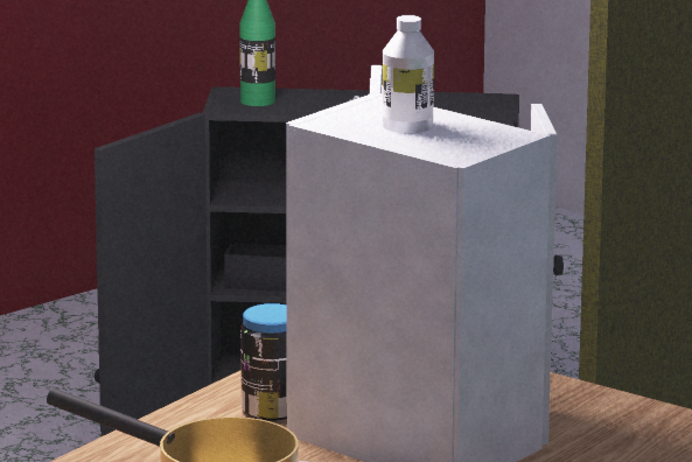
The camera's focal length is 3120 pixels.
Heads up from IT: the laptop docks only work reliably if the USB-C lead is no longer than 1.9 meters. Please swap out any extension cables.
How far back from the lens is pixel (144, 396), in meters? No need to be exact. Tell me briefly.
Depth: 5.3 meters.

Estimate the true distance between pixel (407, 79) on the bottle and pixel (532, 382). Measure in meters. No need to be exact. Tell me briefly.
Straight line: 0.4 meters.

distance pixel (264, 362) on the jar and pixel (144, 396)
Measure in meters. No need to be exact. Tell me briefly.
It comes to 1.2 meters.

